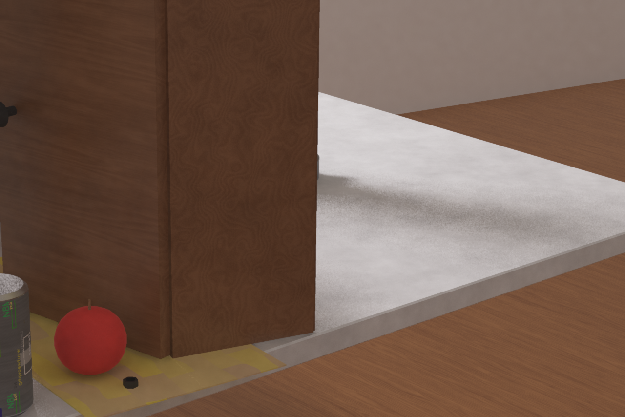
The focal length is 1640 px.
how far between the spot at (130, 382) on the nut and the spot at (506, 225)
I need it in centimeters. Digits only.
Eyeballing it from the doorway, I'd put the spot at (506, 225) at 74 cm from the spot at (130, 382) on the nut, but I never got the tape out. 65
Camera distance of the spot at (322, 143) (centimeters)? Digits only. 238
